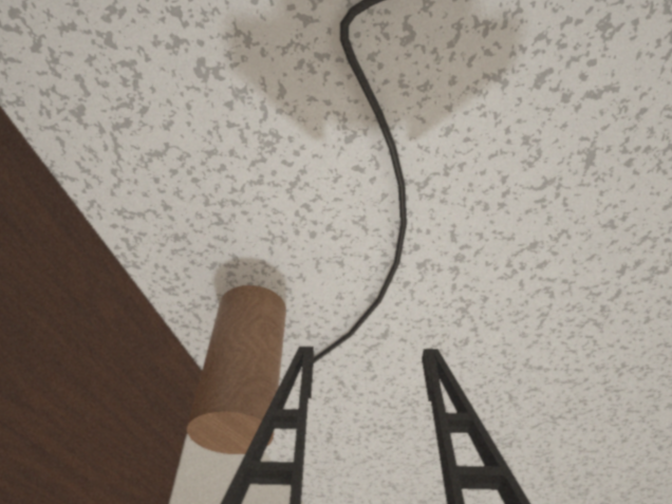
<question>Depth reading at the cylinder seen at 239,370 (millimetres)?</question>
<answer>around 213 millimeters</answer>
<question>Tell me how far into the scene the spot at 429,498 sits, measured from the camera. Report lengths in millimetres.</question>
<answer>around 451 millimeters</answer>
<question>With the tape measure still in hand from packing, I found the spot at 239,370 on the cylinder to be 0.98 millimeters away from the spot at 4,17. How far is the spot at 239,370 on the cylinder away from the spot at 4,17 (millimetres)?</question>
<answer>That 0.98 millimeters doesn't fit this picture. I'd estimate 168 millimeters.</answer>
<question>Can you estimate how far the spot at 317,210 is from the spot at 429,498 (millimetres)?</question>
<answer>around 364 millimeters</answer>
